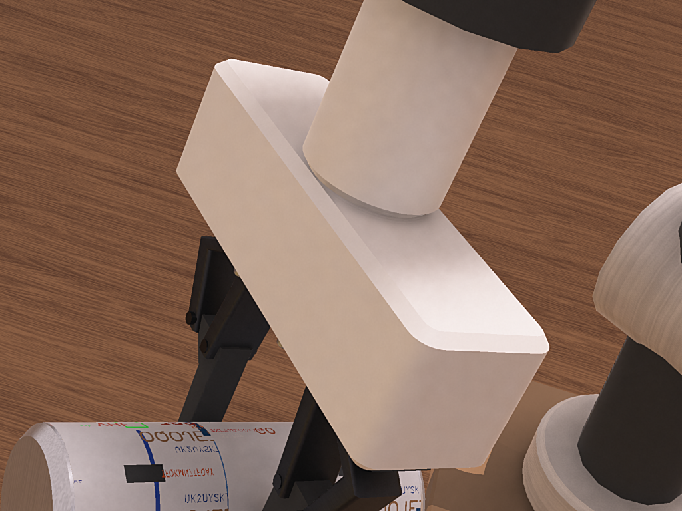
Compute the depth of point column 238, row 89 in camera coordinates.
37.4 cm
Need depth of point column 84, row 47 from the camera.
218.1 cm
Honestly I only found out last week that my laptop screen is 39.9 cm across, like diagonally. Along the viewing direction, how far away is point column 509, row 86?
240.3 cm
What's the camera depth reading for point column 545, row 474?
70.6 cm
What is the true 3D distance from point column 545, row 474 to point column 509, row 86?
177 cm
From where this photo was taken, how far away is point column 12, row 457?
38.1 cm
